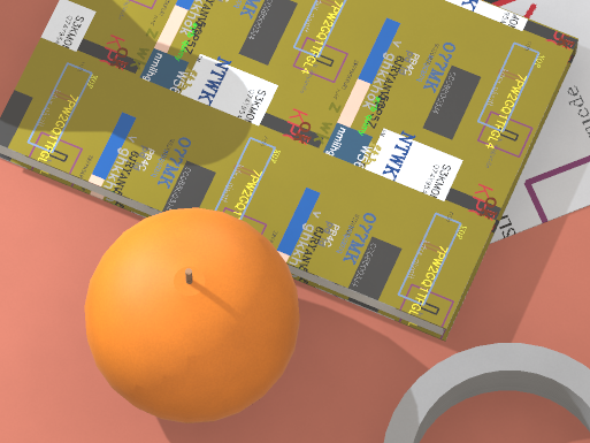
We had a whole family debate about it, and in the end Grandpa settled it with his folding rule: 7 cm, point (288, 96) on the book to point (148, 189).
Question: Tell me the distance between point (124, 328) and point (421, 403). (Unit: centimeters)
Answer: 13 cm

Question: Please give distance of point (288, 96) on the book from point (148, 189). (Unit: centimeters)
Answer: 7 cm

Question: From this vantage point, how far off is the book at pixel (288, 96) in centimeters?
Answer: 167 cm

